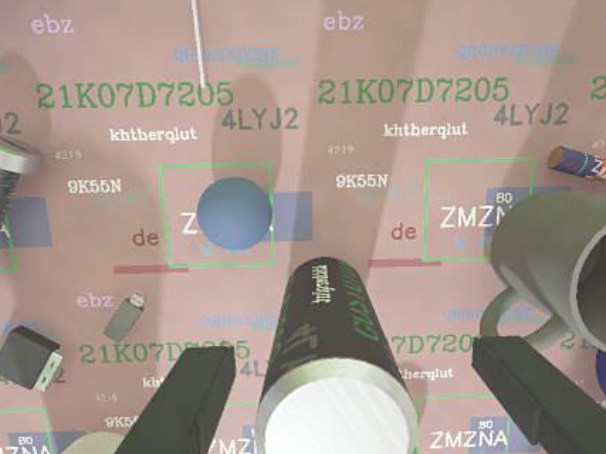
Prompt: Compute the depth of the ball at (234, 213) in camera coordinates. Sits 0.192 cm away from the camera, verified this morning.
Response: Roughly 0.192 m. The 0.192 cm figure must have the wrong number or unit.

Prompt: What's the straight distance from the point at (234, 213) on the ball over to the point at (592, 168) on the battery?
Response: Roughly 0.213 m.

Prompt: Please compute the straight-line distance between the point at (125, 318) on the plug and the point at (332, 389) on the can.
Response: My estimate is 0.186 m.

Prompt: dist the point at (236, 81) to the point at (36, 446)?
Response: Around 0.294 m.

